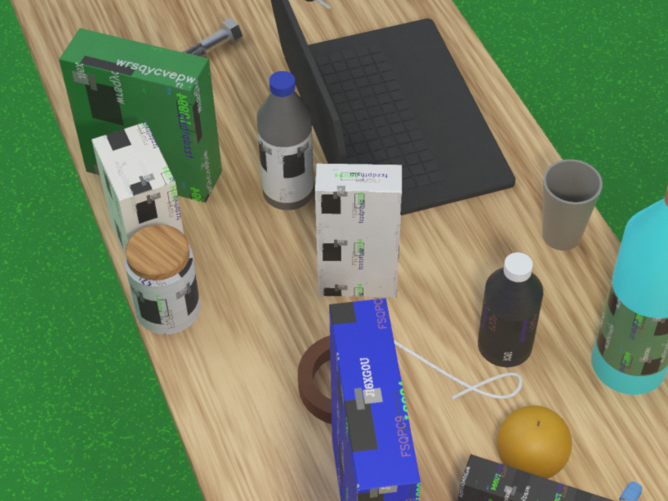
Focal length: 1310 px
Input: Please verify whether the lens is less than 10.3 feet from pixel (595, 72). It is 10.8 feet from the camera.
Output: No.
